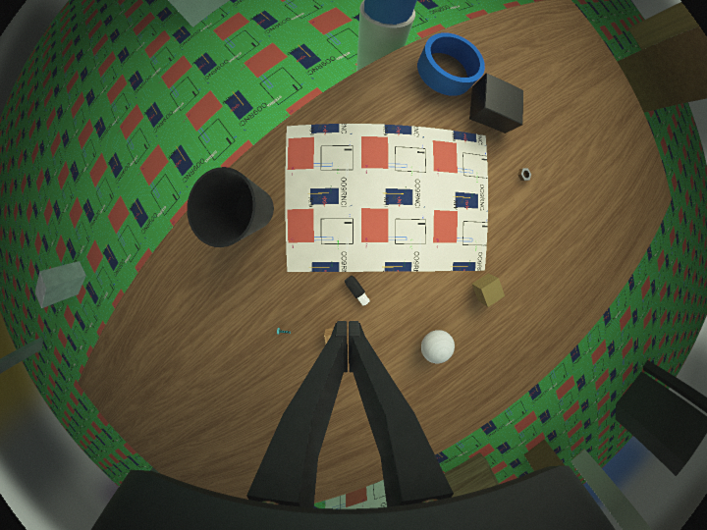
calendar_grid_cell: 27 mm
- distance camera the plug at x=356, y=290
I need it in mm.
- 358 mm
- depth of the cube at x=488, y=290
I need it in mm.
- 342 mm
